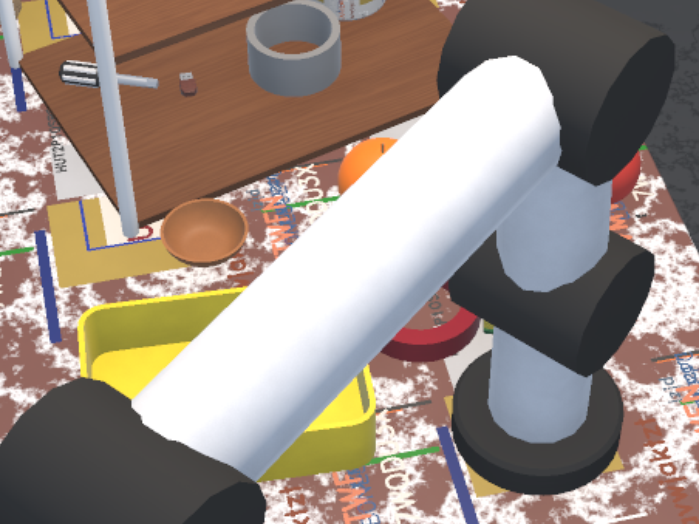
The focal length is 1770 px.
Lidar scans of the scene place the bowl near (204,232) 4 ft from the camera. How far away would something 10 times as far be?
40 ft

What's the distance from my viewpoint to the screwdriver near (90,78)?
4.3 ft

